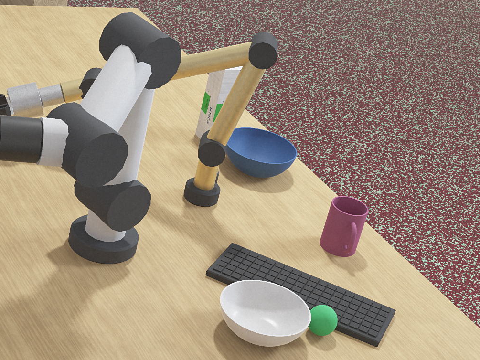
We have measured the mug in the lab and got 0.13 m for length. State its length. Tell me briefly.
The longest visible dimension of the mug is 0.13 m.

